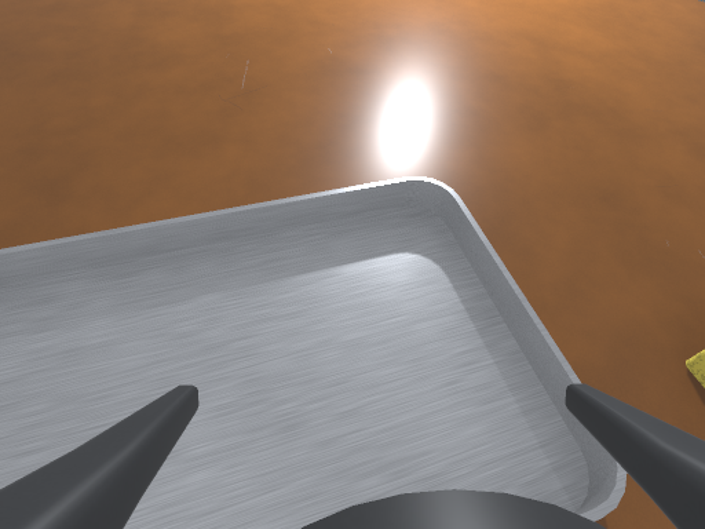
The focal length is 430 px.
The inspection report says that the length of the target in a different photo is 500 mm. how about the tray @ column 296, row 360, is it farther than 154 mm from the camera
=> Yes
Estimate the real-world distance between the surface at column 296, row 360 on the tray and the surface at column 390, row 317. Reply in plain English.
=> Going straight from the surface at column 296, row 360 on the tray to the surface at column 390, row 317 covers 49 mm.
